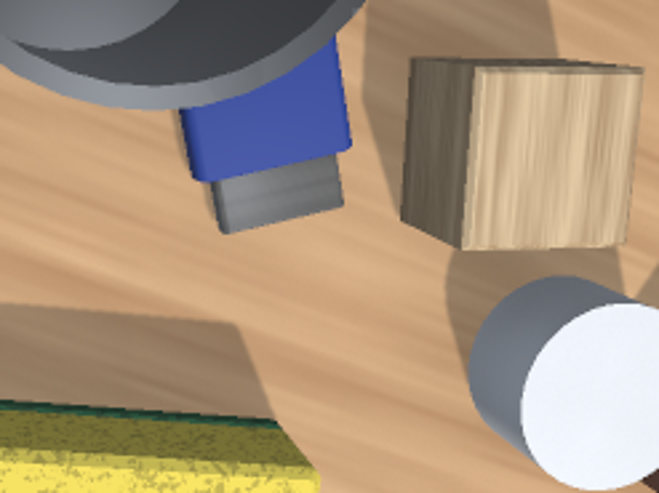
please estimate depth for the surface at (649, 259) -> 29.8 cm
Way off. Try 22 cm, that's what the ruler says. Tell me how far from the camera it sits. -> 22 cm
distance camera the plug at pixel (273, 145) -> 18.8 cm
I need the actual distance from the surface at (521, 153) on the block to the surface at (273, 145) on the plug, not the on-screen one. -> 3.6 cm
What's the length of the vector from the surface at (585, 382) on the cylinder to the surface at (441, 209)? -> 3.7 cm
